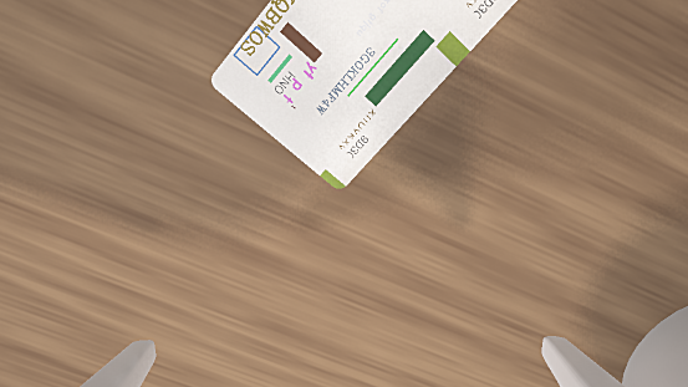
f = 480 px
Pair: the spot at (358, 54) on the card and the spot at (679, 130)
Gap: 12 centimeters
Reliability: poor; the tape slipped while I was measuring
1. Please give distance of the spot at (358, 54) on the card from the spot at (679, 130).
Looks like 10.7 centimeters.
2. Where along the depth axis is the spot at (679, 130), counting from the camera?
Estimated at 15.4 centimeters.
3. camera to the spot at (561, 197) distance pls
16 centimeters.
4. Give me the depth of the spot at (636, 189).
16 centimeters from the camera.
